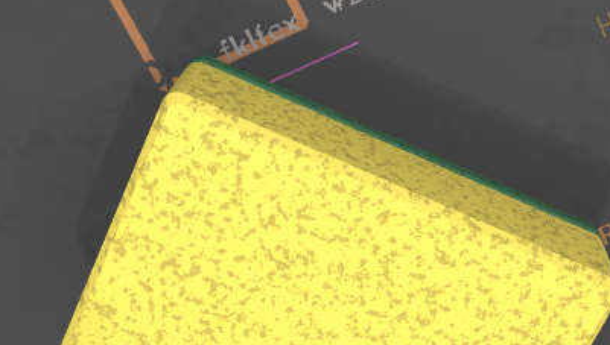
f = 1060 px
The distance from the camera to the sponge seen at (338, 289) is 24.8 centimeters.
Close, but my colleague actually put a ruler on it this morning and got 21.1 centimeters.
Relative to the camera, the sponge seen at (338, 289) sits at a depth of 21.1 centimeters.
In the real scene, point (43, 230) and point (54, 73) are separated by 3.7 centimeters, point to point.
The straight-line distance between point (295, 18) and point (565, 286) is 7.8 centimeters.
